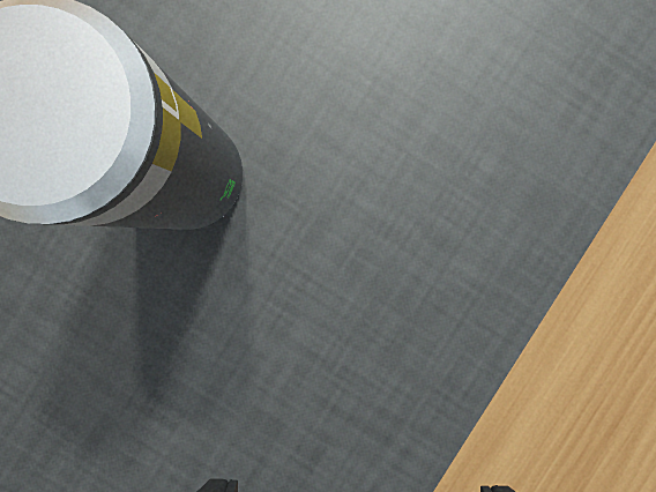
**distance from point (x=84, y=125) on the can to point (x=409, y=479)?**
Straight-line distance, point (x=84, y=125) on the can to point (x=409, y=479): 21.9 cm.

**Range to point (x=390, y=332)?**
Seen from the camera, point (x=390, y=332) lies at a depth of 25.2 cm.

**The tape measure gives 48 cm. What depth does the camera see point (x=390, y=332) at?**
The camera sees point (x=390, y=332) at a depth of 48 cm.

